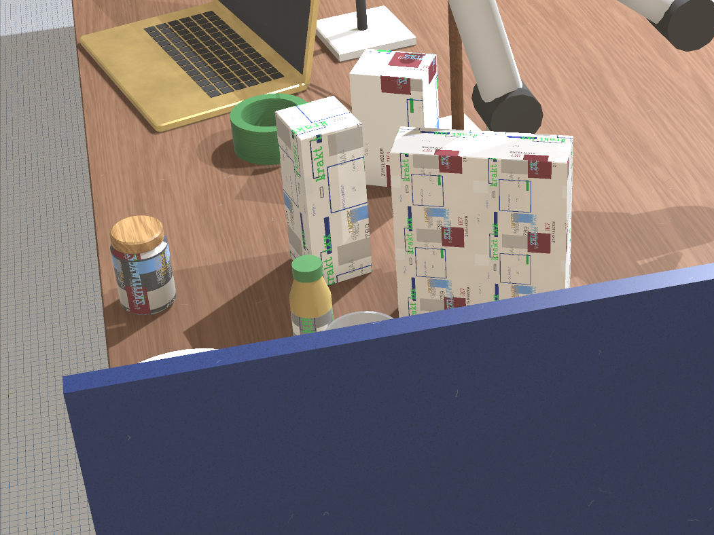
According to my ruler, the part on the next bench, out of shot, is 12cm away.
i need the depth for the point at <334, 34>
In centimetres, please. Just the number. 212.7
